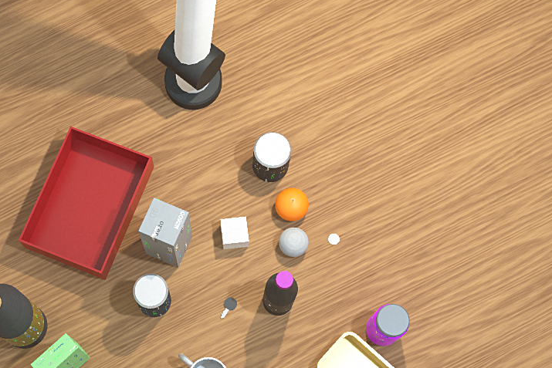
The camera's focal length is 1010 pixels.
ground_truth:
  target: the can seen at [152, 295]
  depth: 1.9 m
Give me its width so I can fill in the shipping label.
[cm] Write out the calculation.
Distance from the camera = 190.0 cm (your figure)
Opposite edges: (137, 303), (168, 287)
Apparent span = √((168 - 137)² + (303 - 287)²) = 35 px
True span = distance from the camera × apparent span / focal length = 190.0 × 35 / 1010 = 6.6 cm
